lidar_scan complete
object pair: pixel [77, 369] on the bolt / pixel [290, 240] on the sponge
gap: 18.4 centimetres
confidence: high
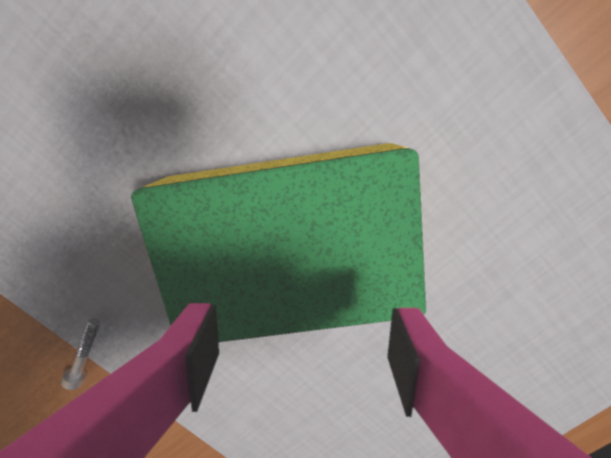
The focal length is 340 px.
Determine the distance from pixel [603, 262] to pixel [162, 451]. 34.1 centimetres
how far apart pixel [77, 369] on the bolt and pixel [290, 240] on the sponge 18.4 centimetres
